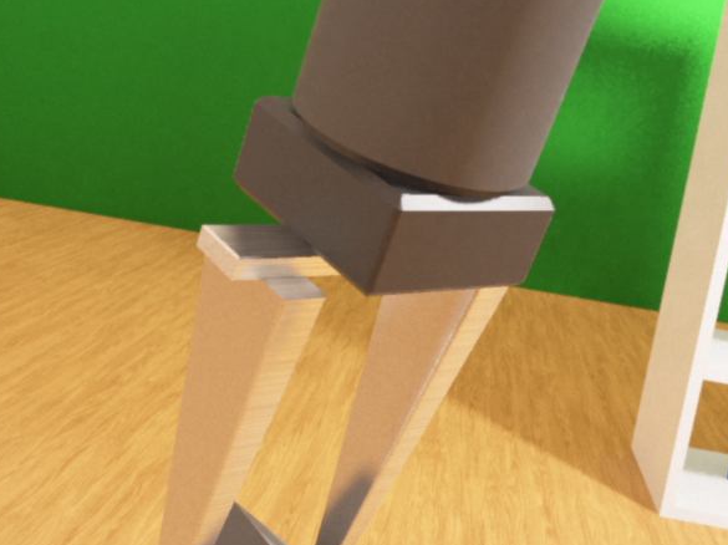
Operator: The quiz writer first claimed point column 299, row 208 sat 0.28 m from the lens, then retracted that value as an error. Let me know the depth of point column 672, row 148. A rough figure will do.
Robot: 2.97 m
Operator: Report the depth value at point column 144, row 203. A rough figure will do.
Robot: 3.16 m
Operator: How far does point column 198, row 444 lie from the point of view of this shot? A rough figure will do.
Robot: 0.27 m
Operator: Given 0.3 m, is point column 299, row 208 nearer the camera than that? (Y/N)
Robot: Y
